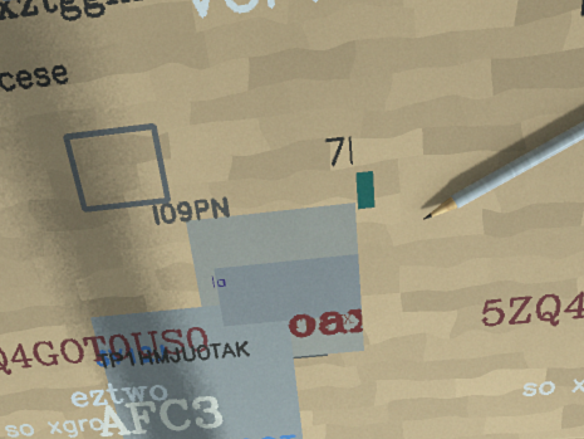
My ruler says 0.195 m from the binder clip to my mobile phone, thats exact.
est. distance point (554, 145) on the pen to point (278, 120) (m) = 0.149
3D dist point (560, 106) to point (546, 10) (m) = 0.049
